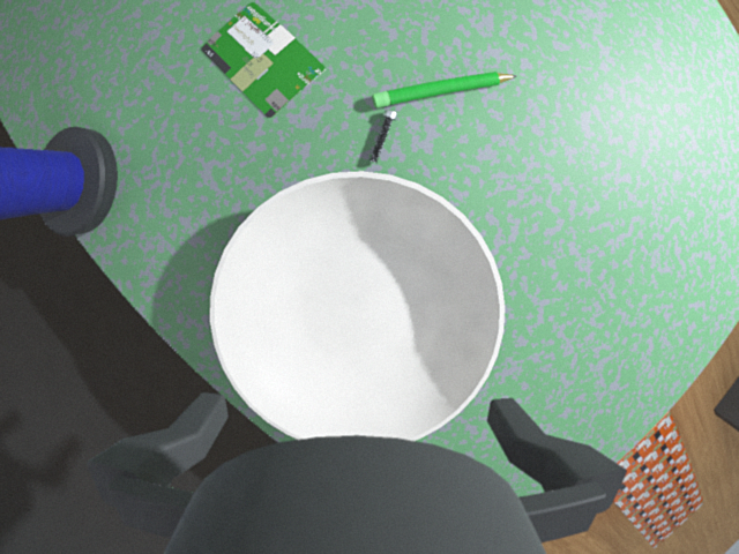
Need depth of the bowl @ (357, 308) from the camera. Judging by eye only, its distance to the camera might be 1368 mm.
260 mm
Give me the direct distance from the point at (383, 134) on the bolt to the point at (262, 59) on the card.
105 mm
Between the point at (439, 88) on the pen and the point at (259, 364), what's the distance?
227 mm
